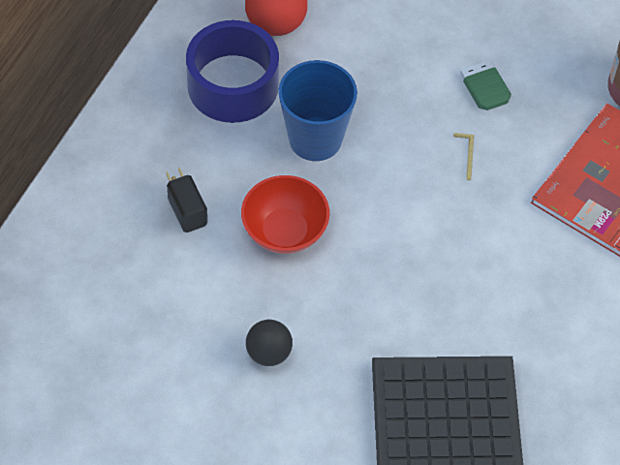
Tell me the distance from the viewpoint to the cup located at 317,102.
169 cm

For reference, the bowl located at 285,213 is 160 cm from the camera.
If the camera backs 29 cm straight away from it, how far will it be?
189 cm

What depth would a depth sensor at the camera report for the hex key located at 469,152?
164 cm

